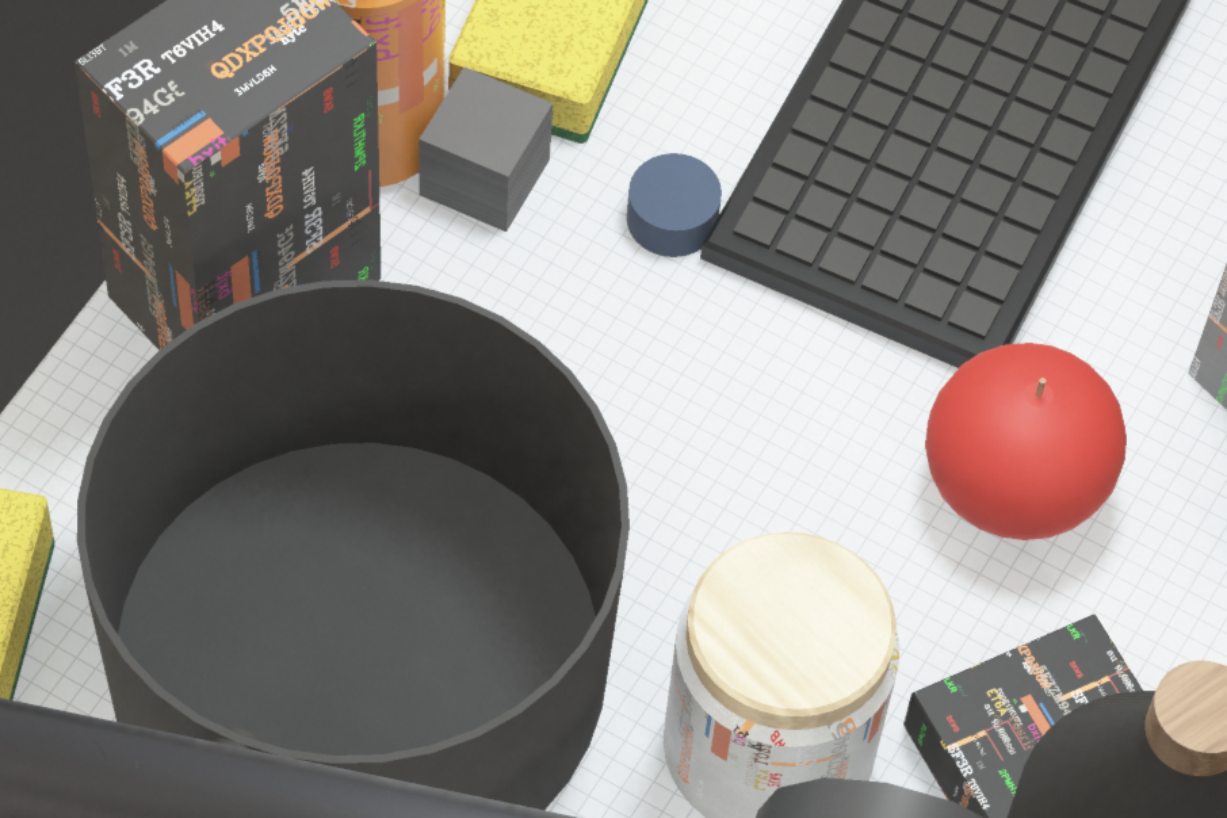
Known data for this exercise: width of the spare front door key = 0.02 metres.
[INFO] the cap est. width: 0.04 metres
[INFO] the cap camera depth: 1.5 metres
